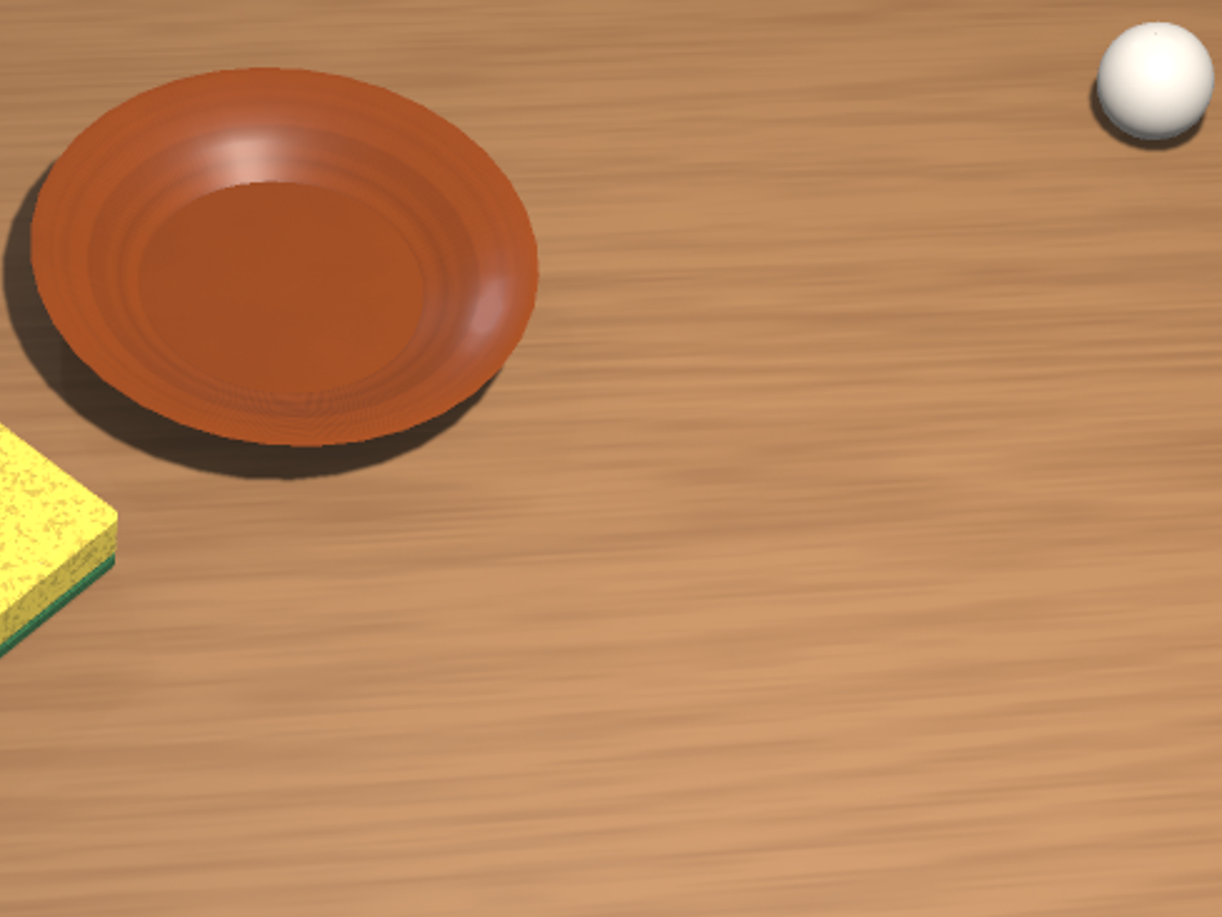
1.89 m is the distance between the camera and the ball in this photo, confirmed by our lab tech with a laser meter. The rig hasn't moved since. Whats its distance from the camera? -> 1.89 m
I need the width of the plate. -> 0.22 m
